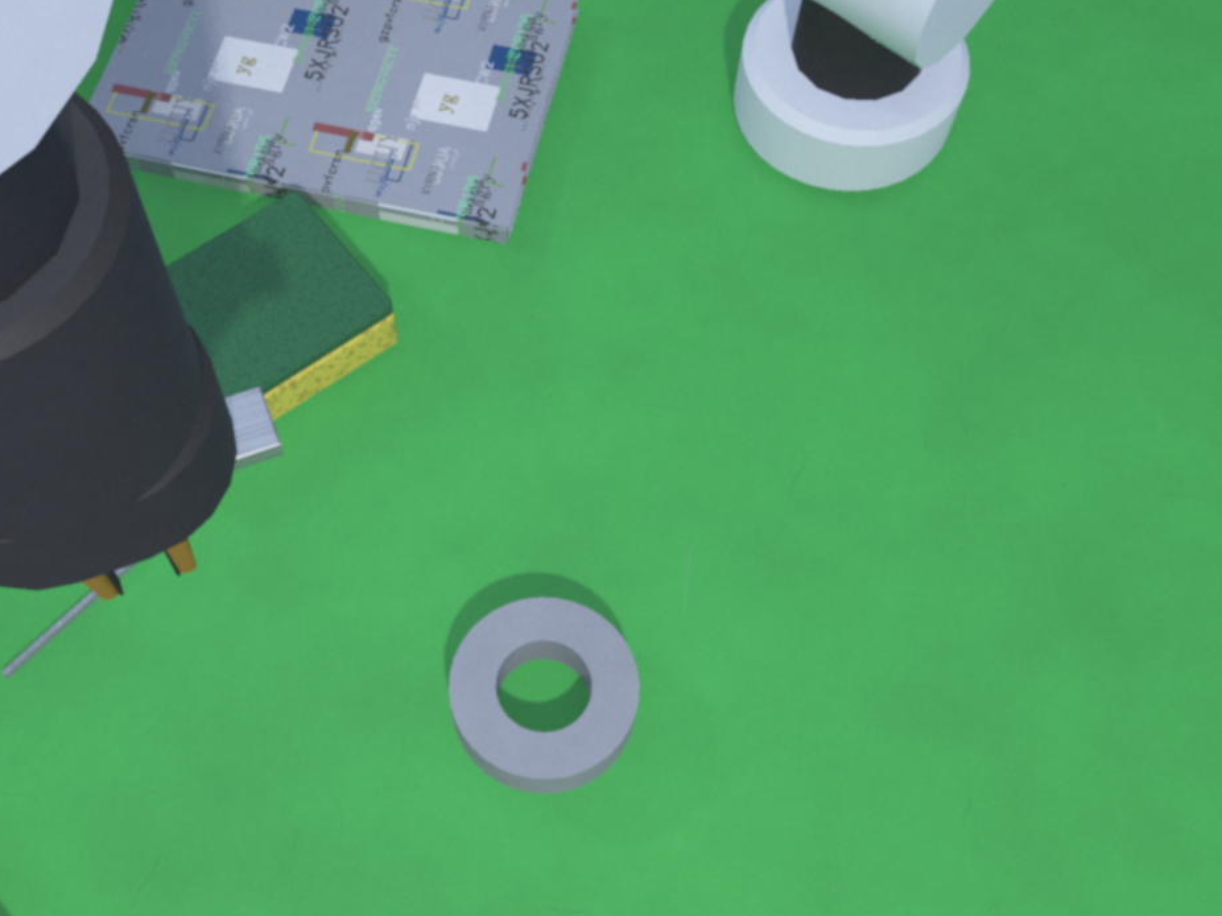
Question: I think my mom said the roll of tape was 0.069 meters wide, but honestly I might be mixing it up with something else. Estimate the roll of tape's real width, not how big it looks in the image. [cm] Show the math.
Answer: Depth: about 46.9 cm
Endpoints: (450, 695), (638, 695)
Size in the image = 638 - 450 = 188 px
Focal length: about 1420 px
Actual size = depth * size in the image / focal length = 46.9 * 188 / 1420 = 6.2 cm
